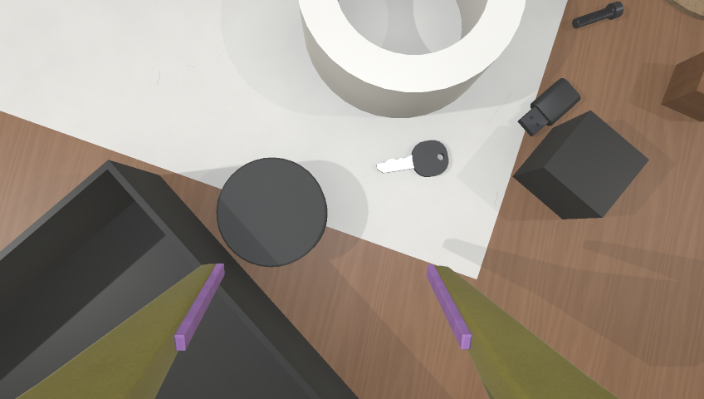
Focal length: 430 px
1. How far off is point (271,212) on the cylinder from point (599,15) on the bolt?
22.1 centimetres
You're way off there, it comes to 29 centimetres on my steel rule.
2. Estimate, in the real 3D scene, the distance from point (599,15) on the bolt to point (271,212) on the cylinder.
29 centimetres
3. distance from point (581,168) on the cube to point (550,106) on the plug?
6.5 centimetres
